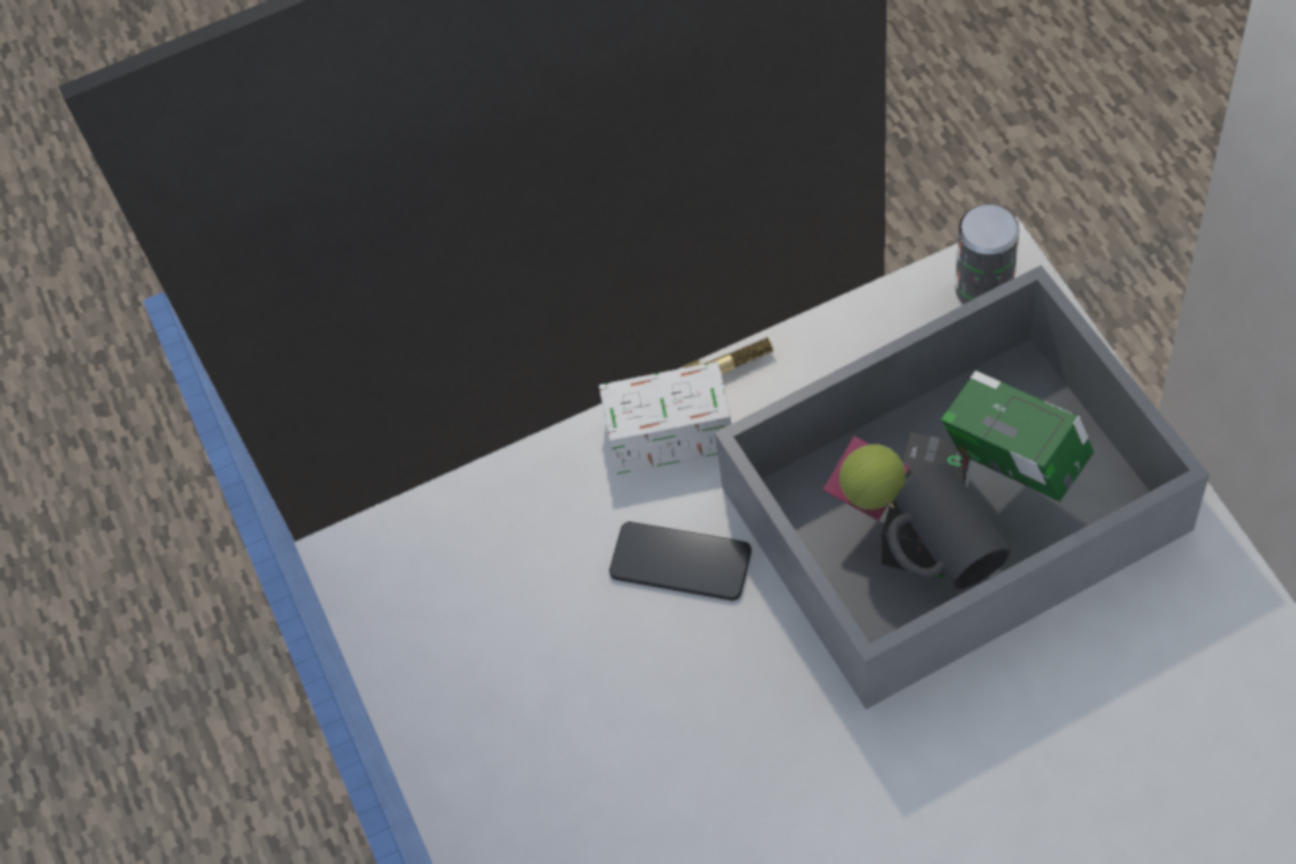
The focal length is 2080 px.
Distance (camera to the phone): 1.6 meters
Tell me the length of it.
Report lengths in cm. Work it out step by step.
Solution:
Depth = 160.0 cm (as stated)
Edge pixels: (615, 549), (745, 572)
Span in pixels = sqrt((745 - 615)^2 + (572 - 549)^2) = 132 px
True span = depth * span in pixels / focal length = 160.0 * 132 / 2080 = 10.2 cm
